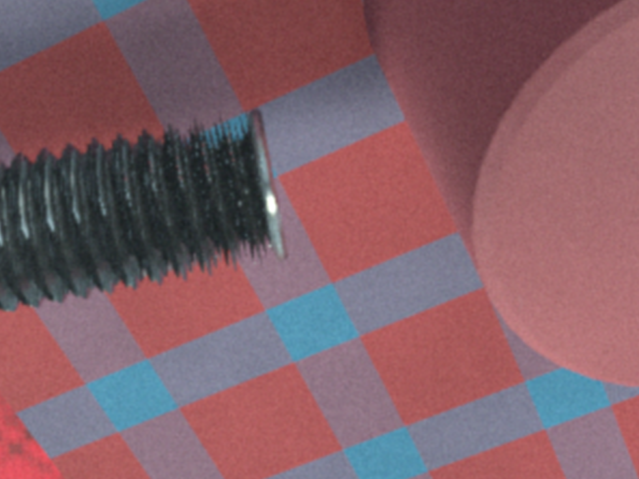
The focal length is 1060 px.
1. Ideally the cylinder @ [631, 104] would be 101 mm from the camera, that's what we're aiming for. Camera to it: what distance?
89 mm.
